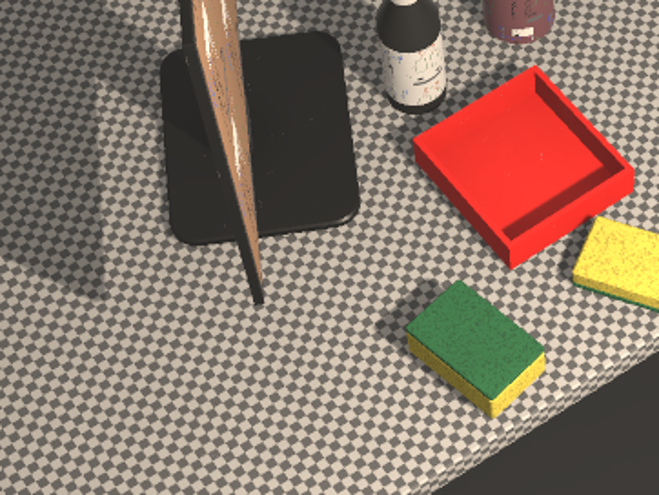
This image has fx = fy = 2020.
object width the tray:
0.5 feet.
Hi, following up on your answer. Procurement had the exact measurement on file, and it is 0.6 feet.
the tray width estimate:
0.6 feet.
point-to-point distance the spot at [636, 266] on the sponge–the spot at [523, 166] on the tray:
0.7 feet.
